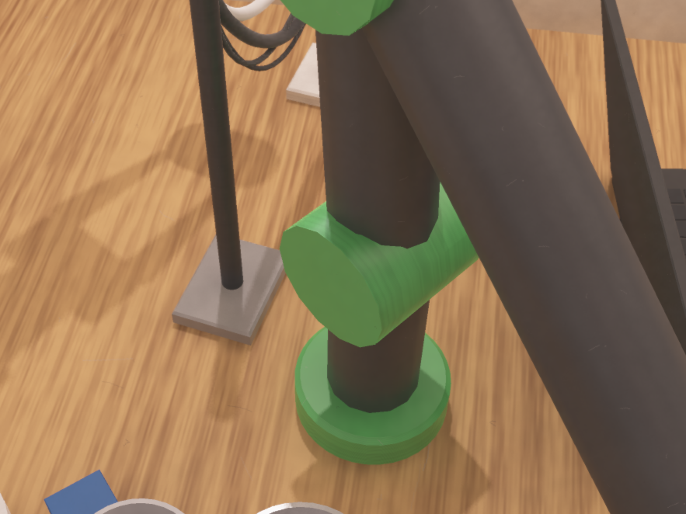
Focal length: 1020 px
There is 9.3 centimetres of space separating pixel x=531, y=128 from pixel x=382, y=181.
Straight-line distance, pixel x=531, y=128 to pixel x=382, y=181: 9.3 centimetres.
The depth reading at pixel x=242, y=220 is 71.5 centimetres.
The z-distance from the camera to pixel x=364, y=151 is 43.4 centimetres.
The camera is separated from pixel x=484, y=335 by 65.6 centimetres.
